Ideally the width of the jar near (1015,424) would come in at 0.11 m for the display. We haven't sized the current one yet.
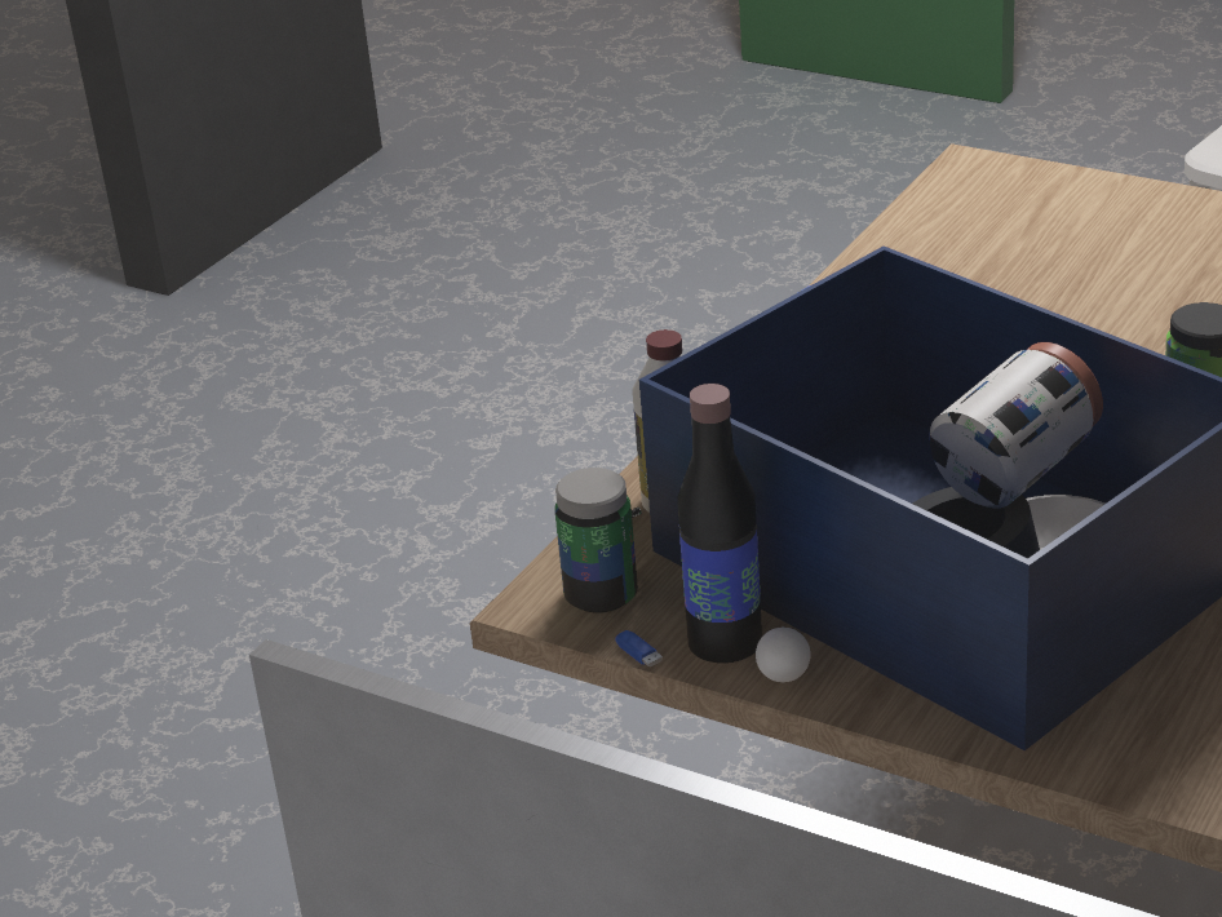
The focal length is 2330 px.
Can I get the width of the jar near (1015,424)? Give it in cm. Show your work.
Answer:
Distance ≈ 183.0 cm
Endpoints: (981, 381), (1052, 465)
Apparent span = √((1052 - 981)² + (465 - 381)²) = 110 px
True span = distance × apparent span / focal length = 183.0 × 110 / 2330 = 8.6 cm
